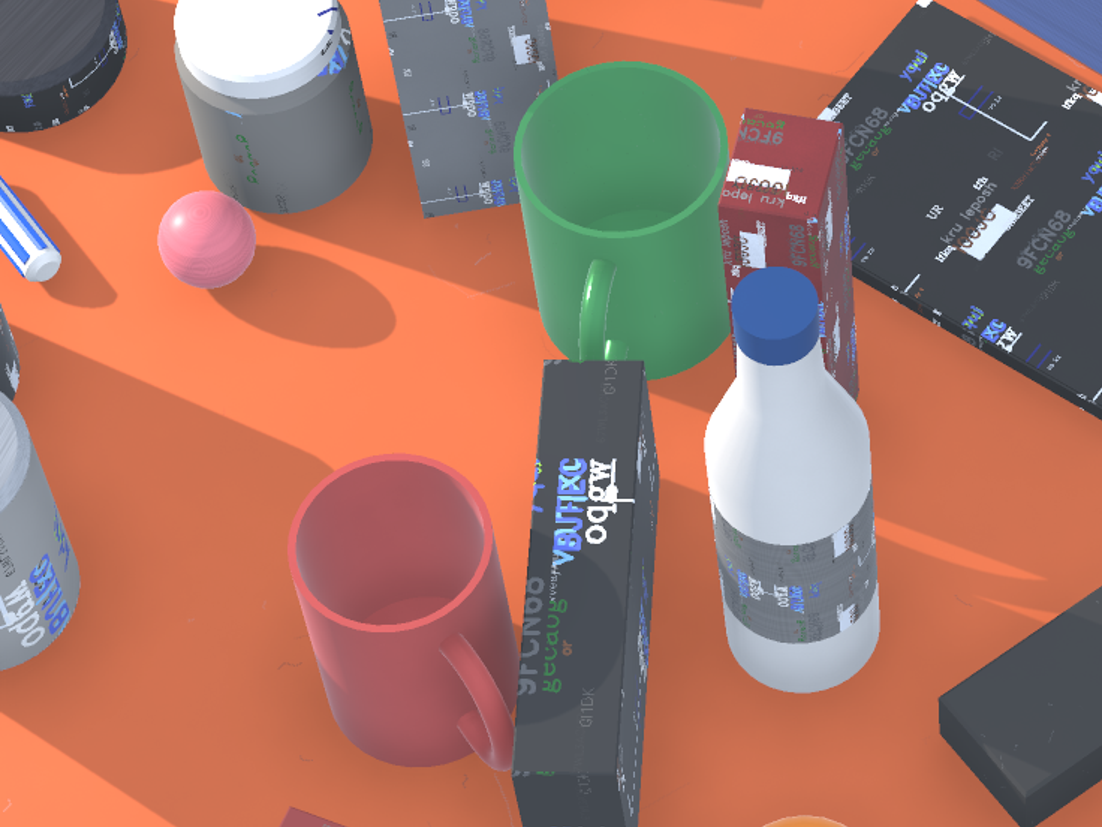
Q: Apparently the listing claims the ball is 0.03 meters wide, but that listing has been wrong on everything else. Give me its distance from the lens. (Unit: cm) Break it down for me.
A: Physical span ≈ 3.9 cm
Endpoints: (172, 204), (241, 273)
Span in pixels = √((241 - 172)² + (273 - 204)²) = 98 px
Focal length ≈ 4380 px
Distance from the camera = focal length × physical span / span in pixels = 4380 × 3.9 / 98 = 174.3 cm
